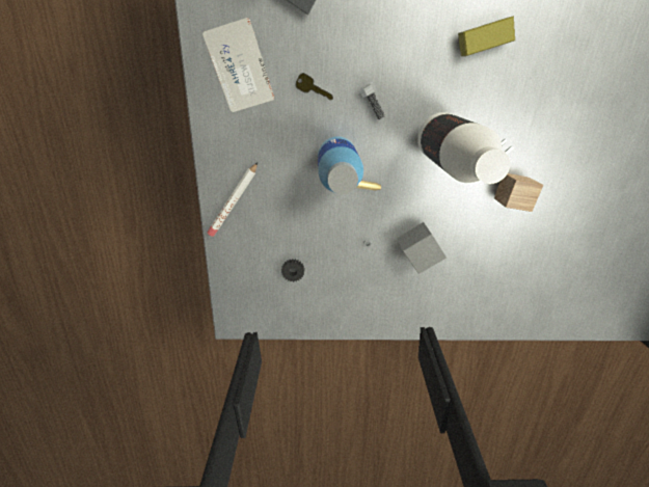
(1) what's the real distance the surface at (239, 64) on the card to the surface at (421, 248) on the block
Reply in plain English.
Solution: 31 centimetres
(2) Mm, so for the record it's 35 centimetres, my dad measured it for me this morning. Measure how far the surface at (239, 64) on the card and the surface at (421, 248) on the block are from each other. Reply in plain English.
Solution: I get 35 centimetres.
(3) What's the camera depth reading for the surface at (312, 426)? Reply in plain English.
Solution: 189 centimetres.
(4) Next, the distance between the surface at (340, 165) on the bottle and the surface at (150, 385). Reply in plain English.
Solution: It comes to 172 centimetres.
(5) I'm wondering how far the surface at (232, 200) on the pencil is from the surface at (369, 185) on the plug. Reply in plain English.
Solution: It comes to 20 centimetres.
